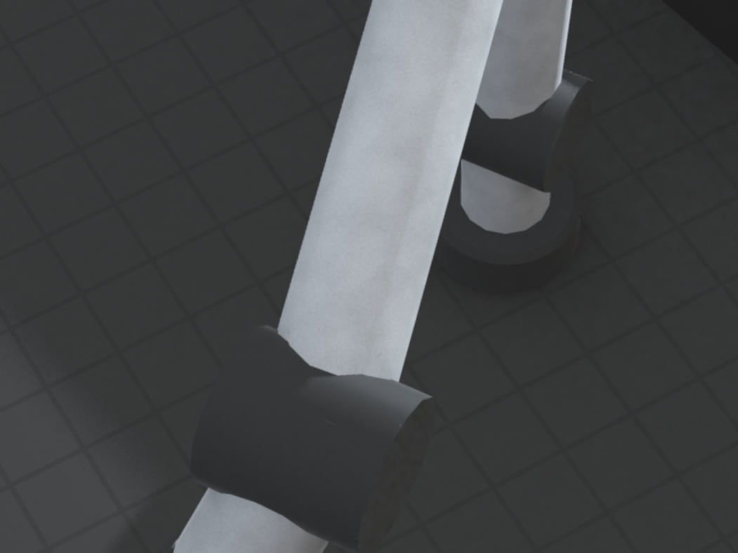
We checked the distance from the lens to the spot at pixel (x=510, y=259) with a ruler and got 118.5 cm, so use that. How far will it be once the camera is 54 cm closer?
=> 64.5 cm.
